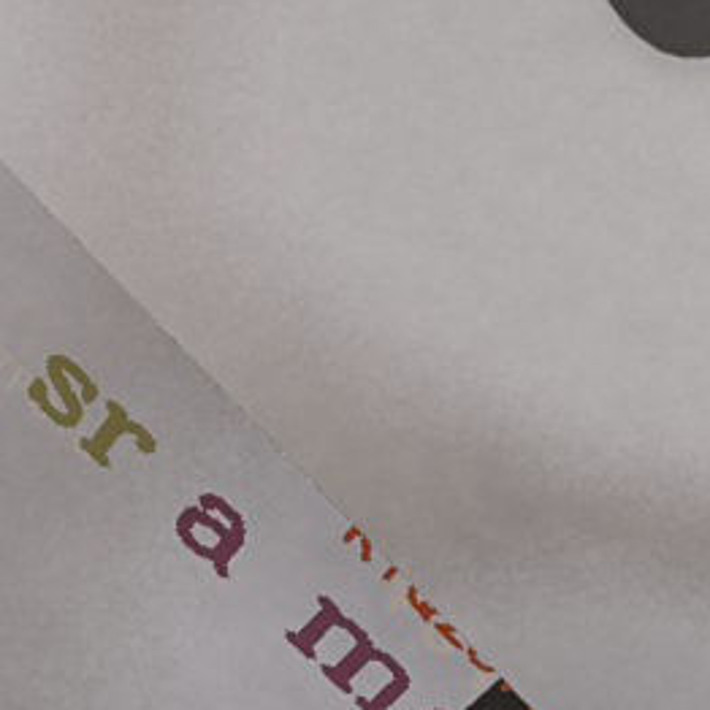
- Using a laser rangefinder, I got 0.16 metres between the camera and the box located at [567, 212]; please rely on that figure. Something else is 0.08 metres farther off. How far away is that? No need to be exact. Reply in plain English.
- That would be 0.24 metres.
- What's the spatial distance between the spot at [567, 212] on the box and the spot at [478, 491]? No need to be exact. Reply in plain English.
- It comes to 0.04 metres.
